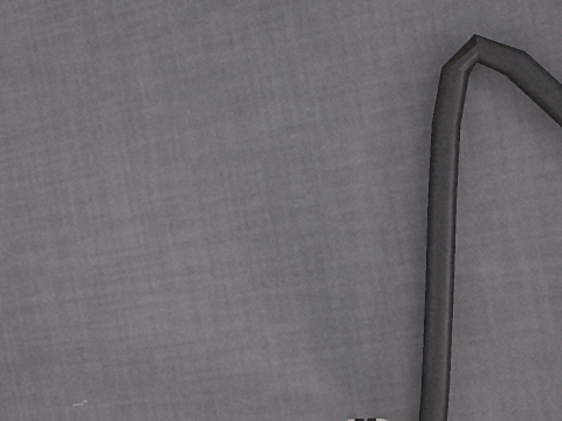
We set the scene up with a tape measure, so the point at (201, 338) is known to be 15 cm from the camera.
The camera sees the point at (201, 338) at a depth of 15 cm.
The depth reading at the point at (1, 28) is 16 cm.
